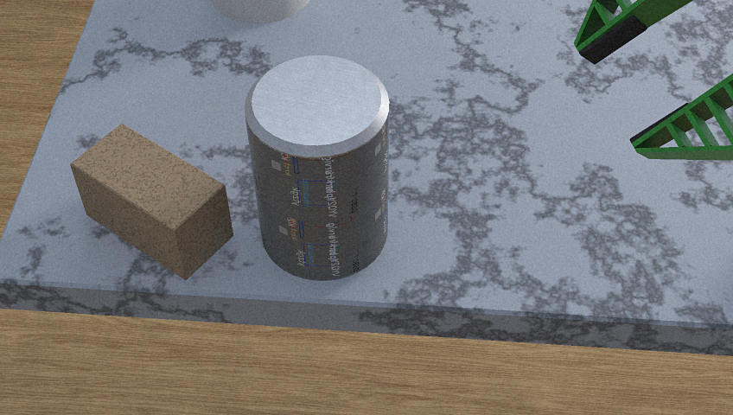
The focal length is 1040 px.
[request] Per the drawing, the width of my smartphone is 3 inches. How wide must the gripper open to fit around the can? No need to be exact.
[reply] 3 inches, roughly.
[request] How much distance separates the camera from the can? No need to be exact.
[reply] Close to 20 inches.
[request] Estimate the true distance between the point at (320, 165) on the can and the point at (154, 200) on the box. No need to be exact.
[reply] Approximately 4 inches.
